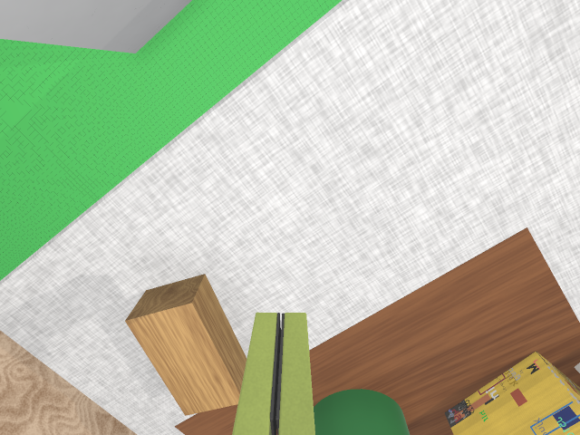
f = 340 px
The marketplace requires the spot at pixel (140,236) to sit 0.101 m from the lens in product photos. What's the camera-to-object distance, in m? 0.214 m.
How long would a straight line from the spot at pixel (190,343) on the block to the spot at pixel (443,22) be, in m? 0.221 m.
